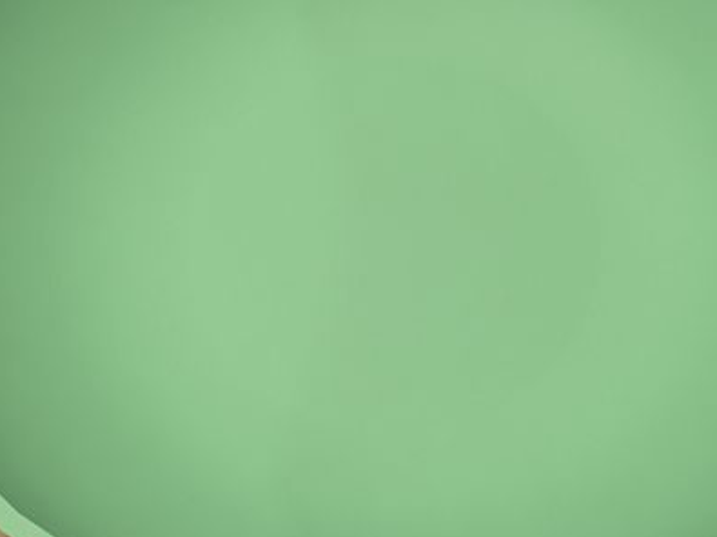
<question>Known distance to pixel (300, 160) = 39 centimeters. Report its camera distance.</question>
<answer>39 centimeters</answer>
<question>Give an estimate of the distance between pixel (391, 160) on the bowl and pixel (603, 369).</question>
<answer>4.4 centimeters</answer>
